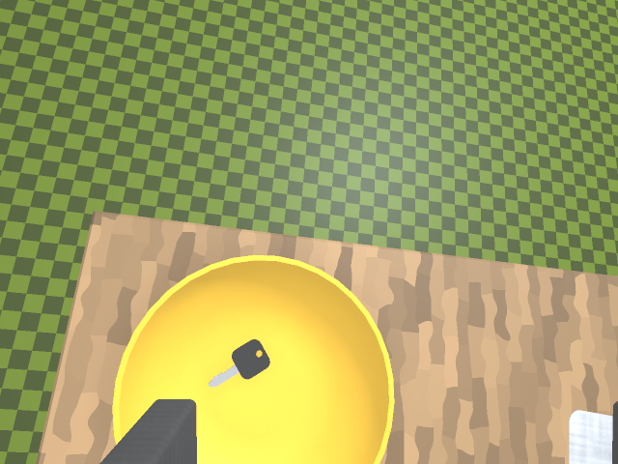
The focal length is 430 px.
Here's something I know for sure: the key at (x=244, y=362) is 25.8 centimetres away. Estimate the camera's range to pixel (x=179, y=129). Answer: 99.7 centimetres
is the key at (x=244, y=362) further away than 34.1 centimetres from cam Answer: nope
